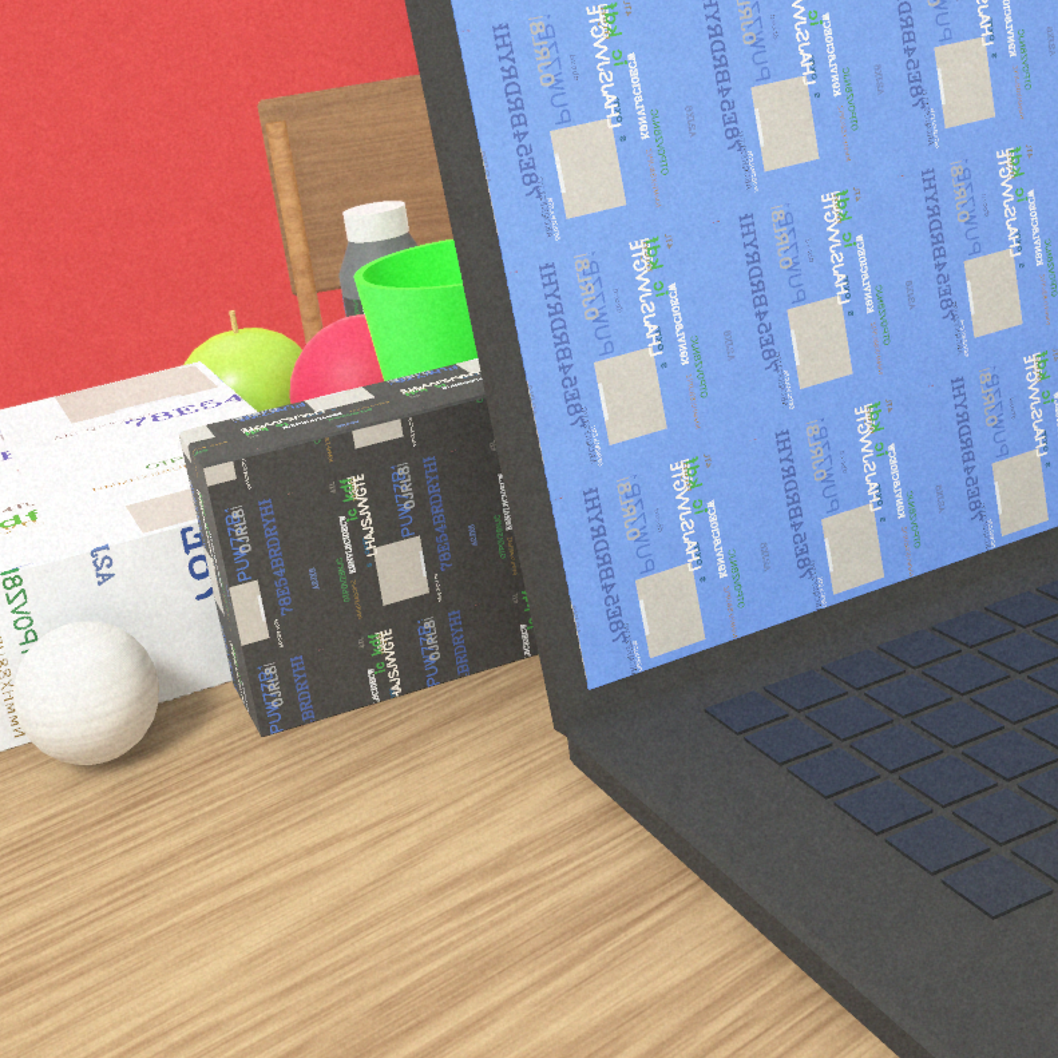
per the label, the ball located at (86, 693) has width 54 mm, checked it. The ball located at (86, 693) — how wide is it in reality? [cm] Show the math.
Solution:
Real size ≈ 5.4 cm (from the question)
So the width is 5.4 cm.
